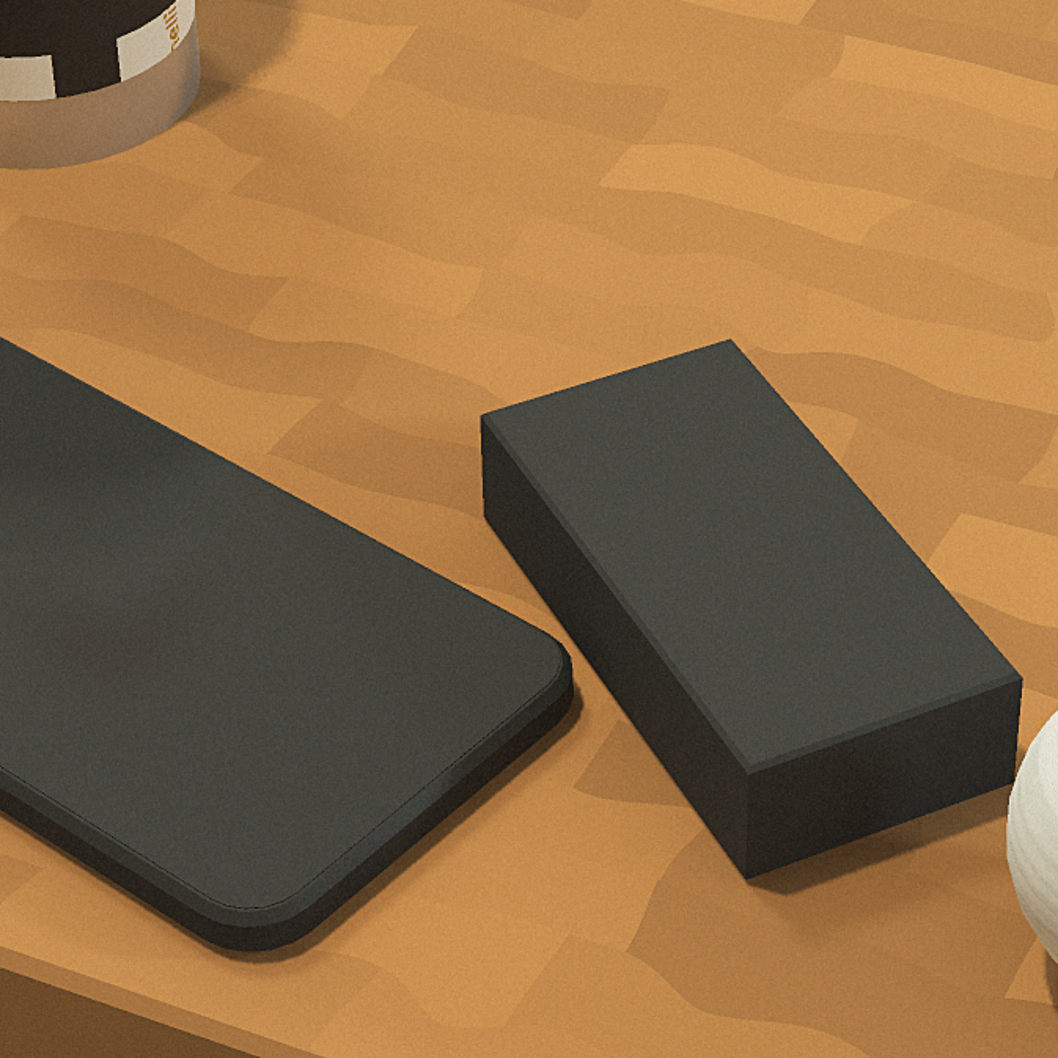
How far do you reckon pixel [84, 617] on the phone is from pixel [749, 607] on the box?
Around 10.3 cm
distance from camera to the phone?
Around 54.7 cm
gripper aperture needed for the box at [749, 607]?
Around 4.9 cm
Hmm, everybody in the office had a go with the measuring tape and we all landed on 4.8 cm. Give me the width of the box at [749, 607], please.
4.8 cm
